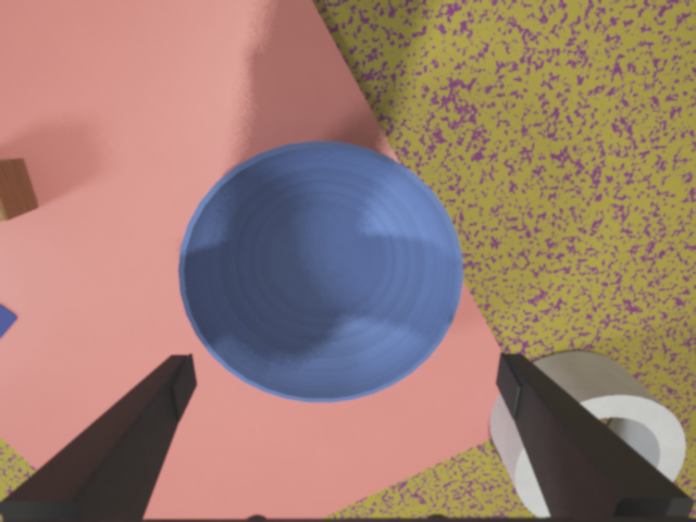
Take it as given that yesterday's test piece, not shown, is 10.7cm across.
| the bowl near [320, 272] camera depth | 28cm |
